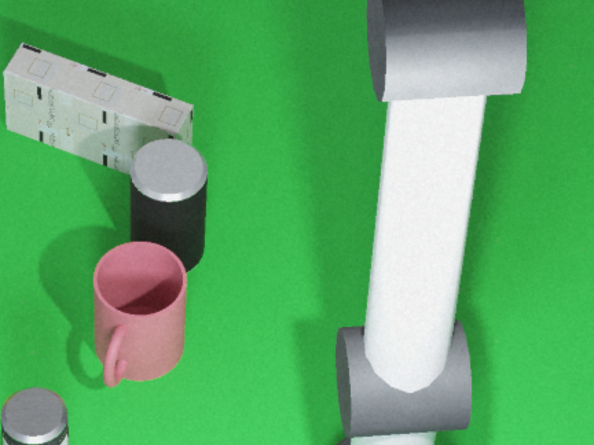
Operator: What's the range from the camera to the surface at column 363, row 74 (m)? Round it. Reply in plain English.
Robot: 2.5 m.
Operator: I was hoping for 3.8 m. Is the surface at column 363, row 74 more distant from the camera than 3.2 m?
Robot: No
